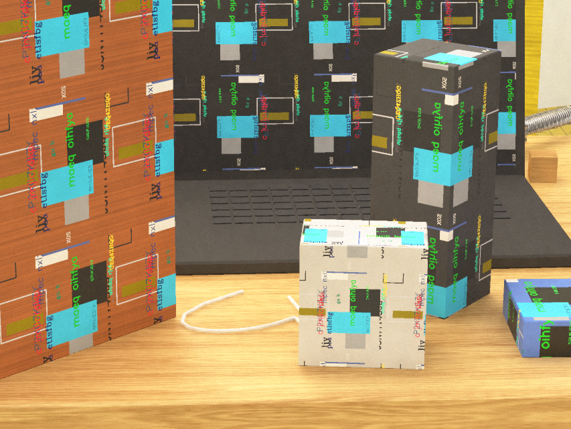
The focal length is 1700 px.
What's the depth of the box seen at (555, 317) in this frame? Approximately 123.7 centimetres.
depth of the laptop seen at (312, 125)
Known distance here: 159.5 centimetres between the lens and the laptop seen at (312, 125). 159.5 centimetres.
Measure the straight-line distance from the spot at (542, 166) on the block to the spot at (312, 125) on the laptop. Approximately 22.6 centimetres.
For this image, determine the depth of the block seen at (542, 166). Approximately 162.7 centimetres.
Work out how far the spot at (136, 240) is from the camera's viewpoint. Approximately 124.6 centimetres.
